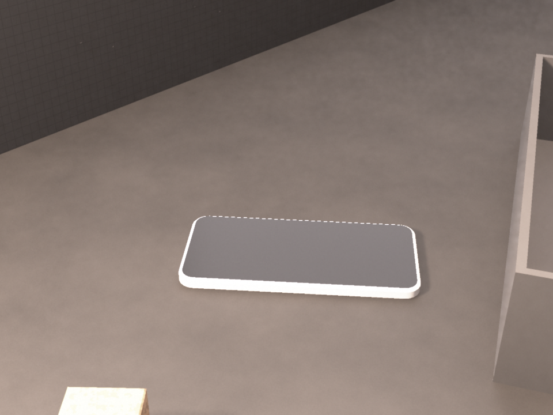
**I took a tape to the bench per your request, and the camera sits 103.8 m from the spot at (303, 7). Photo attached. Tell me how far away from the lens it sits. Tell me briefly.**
I think there's been a mix-up: it looks like 103.8 cm, not 103.8 m.

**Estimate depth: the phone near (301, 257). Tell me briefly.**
I'd say 51.7 cm.

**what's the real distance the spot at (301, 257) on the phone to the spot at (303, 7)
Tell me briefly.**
It's about 59.8 cm.

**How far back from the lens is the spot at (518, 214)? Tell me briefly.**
Depth: 47.3 cm.

